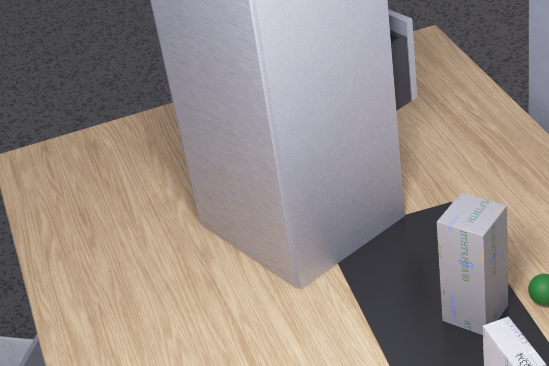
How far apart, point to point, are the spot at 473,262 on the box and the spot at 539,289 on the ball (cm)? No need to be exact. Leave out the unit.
14

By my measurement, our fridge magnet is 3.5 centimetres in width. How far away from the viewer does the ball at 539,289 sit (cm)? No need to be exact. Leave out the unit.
162

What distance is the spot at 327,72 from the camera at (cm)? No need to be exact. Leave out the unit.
158

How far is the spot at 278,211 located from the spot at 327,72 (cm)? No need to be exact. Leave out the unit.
22

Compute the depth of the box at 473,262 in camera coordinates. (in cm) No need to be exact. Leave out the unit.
153

